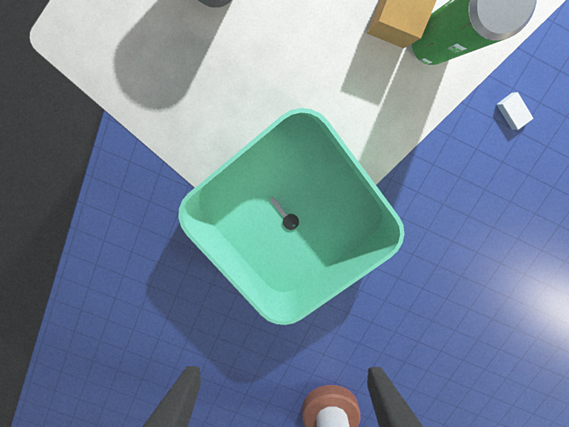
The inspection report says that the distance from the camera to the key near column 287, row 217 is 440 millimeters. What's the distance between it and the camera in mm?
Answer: 440 millimeters
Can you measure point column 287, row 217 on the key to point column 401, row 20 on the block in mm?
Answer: 253 millimeters
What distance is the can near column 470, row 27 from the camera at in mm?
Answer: 271 millimeters
